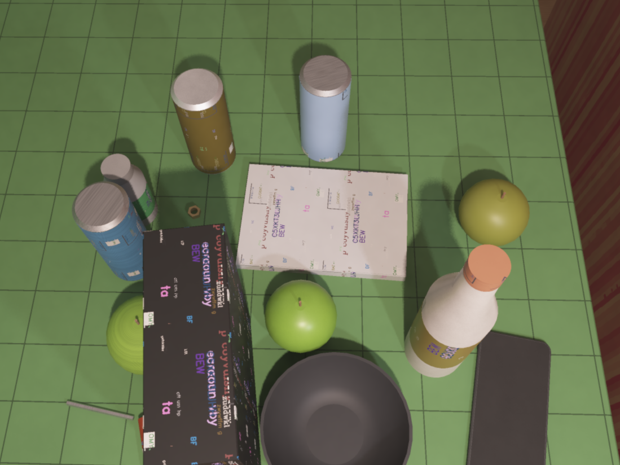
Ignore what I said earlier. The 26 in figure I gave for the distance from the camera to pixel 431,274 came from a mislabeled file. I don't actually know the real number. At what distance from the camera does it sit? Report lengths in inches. 28 in
